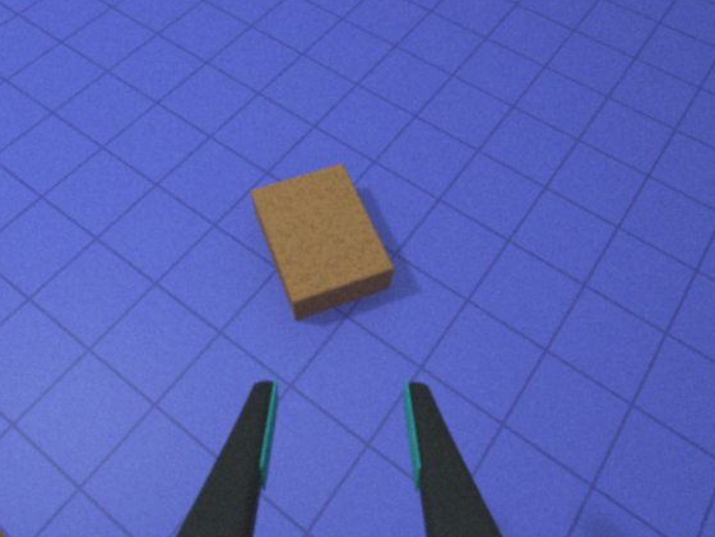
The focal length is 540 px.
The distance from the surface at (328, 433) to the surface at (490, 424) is 7.4cm.
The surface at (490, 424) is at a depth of 24.5cm.
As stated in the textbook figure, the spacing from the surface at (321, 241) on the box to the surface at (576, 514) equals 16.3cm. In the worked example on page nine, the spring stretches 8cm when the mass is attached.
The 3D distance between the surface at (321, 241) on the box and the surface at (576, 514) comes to 16.3cm.
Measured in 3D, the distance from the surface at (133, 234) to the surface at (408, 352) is 15.7cm.
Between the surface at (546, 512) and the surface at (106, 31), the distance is 38cm.
